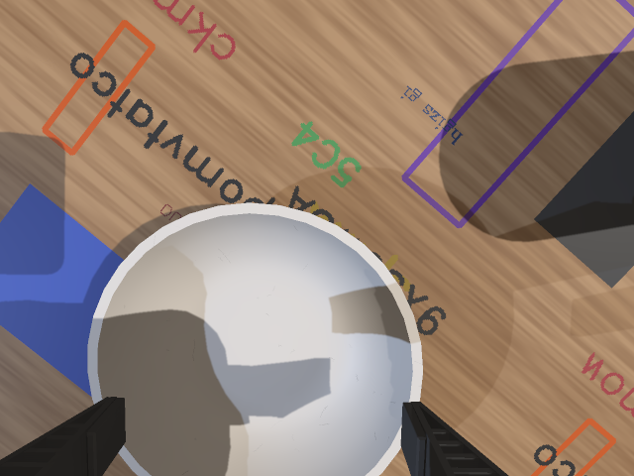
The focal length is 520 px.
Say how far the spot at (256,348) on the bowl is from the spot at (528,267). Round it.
10 centimeters.

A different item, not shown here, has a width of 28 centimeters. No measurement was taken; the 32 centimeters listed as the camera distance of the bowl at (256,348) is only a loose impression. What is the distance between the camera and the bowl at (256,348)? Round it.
18 centimeters.

